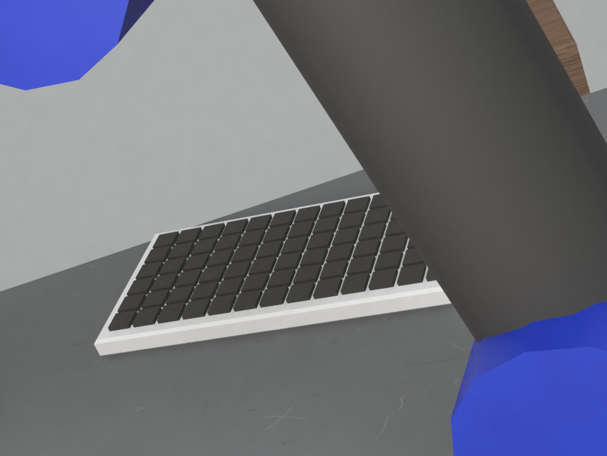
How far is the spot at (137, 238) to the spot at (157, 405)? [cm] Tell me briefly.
Straight line: 194.6 cm.
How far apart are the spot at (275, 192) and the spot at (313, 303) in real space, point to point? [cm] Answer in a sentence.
The distance is about 187.7 cm.
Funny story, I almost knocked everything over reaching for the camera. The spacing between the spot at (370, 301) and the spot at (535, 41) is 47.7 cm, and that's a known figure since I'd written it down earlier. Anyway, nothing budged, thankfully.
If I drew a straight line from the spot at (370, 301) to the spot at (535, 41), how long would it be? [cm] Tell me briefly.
47.7 cm, going by the figure you gave.
